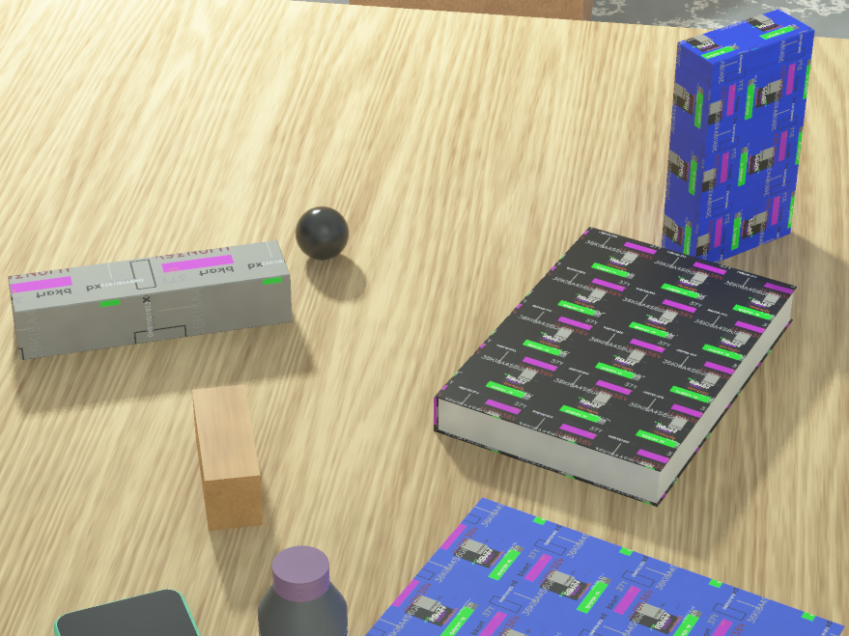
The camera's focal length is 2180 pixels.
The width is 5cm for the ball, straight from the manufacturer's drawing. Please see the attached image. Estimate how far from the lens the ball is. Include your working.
Real span = 5.0 cm (your figure)
Edges: (296, 233), (348, 233)
Span in the image = 348 - 296 = 52 px
Depth = focal length * real span / span in the image = 2180 * 5.0 / 52 = 209.6 cm
